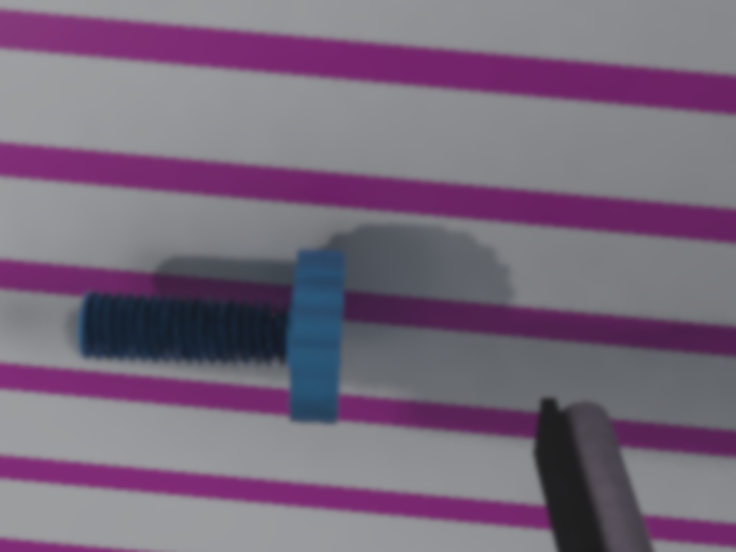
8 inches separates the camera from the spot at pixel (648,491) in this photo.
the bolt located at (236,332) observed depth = 6 inches.
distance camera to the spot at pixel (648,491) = 8 inches.
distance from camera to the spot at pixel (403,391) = 8 inches.
